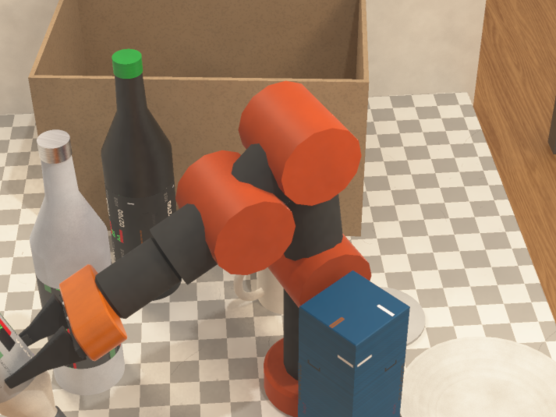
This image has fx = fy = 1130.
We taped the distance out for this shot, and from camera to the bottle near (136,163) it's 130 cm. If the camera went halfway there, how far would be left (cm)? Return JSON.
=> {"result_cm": 65}
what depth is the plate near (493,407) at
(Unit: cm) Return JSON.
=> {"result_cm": 128}
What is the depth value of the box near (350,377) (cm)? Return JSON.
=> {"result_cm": 109}
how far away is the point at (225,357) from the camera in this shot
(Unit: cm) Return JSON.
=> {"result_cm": 135}
